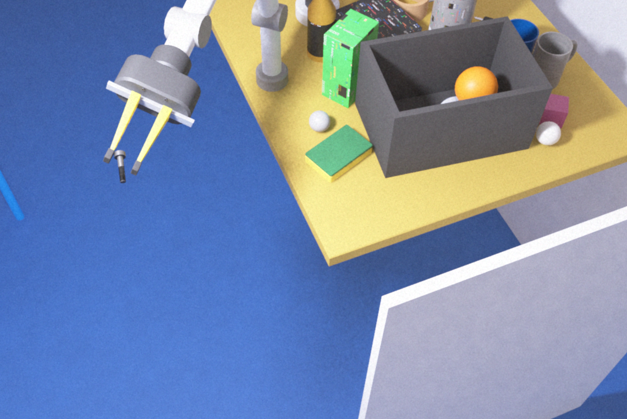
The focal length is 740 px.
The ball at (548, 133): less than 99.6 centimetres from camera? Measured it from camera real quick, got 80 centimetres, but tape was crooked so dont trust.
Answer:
No
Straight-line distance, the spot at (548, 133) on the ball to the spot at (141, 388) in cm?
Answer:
136 centimetres or so.
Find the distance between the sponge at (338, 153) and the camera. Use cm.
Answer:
Approximately 142.1 centimetres.
